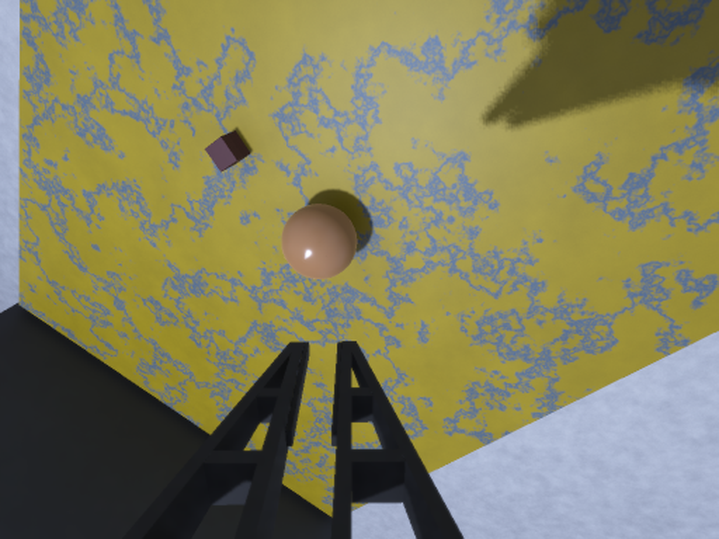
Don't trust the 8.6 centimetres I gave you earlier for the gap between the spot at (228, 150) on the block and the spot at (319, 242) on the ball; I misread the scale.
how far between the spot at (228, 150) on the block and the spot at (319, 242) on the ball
About 11.8 centimetres.
